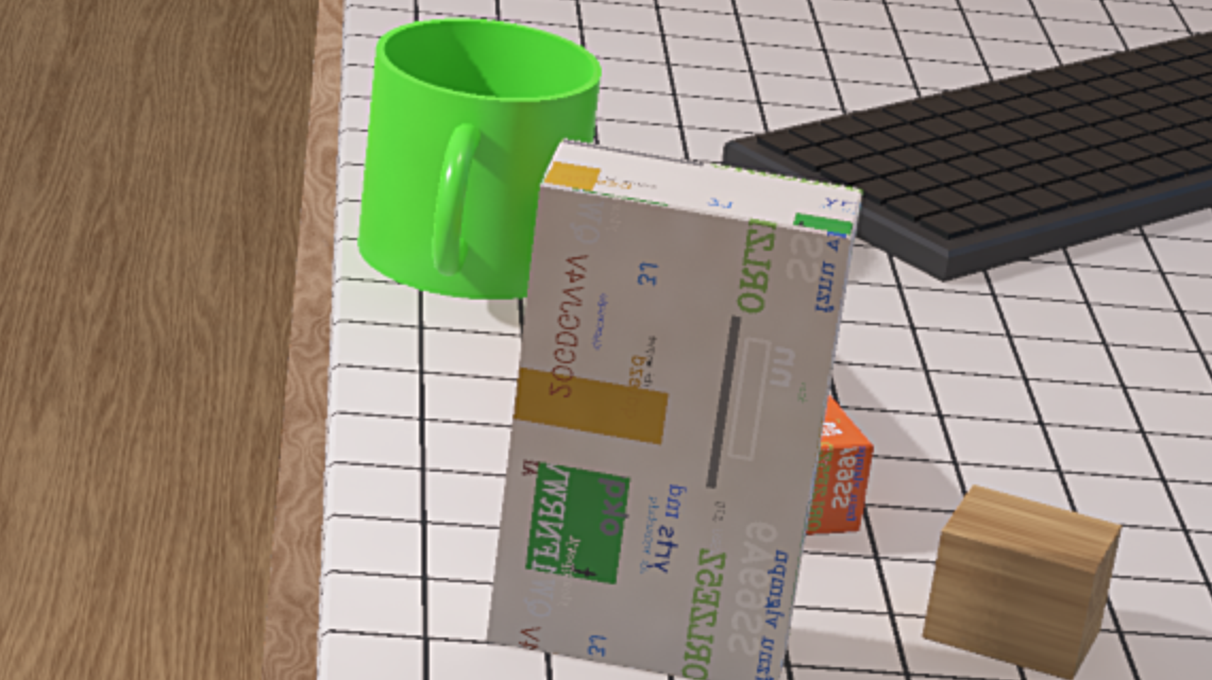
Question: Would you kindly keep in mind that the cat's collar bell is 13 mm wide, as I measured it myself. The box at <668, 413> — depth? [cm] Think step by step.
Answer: Real size ≈ 9.2 cm
Edge pixels: (515, 391), (819, 441)
Size in pixels = √((819 − 515)² + (441 − 391)²) = 308 px
Focal length ≈ 3430 px
Distance from the camera = focal length × real size / size in pixels = 3430 × 9.2 / 308 = 102.5 cm
